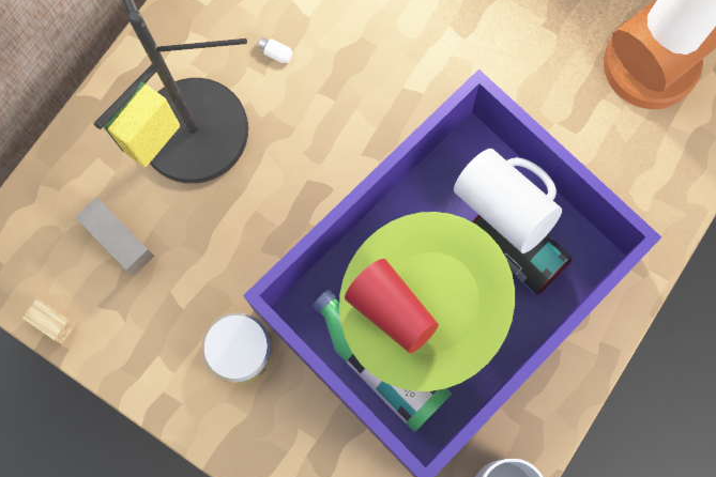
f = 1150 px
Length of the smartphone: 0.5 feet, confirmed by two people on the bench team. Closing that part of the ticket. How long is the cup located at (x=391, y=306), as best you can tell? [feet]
Approx. 0.4 feet

